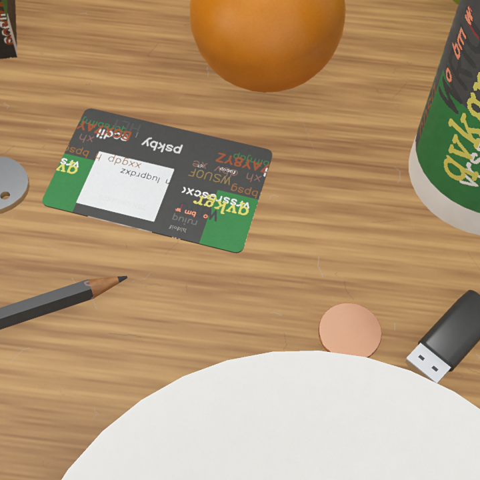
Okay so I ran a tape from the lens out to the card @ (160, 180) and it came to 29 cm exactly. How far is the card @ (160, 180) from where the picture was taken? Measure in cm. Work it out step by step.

Distance = 29.0 cm, as given
No estimate is needed, so the answer is 29.0 cm.
